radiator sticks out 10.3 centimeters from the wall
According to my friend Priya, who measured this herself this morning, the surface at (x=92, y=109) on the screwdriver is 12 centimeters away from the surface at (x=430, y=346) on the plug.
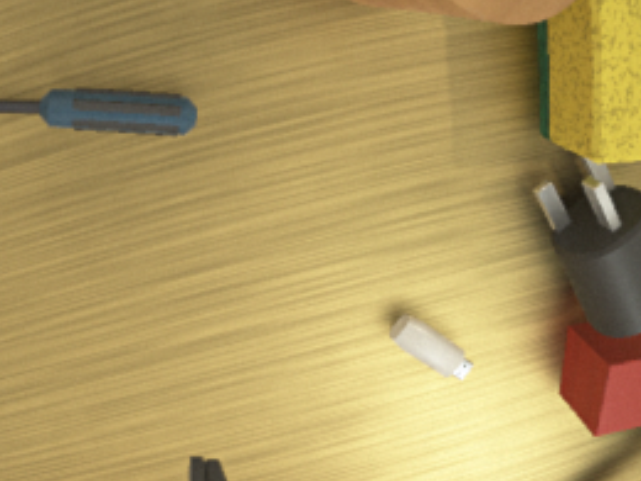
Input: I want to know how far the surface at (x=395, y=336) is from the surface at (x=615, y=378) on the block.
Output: 7.3 centimeters
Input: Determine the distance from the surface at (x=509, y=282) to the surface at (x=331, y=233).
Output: 6.2 centimeters
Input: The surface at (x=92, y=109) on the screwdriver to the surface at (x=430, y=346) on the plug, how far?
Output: 12 centimeters
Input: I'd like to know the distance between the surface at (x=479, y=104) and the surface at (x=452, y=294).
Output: 5.9 centimeters
